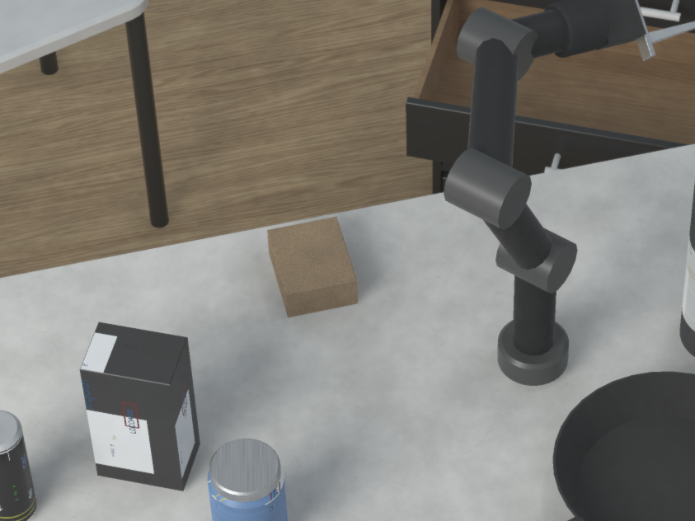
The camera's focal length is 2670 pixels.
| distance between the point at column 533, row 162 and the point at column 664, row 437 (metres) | 0.8 |
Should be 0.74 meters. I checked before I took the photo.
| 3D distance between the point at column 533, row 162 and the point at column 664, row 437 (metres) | 0.74 |
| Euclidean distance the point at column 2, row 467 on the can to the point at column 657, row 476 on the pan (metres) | 0.61 |
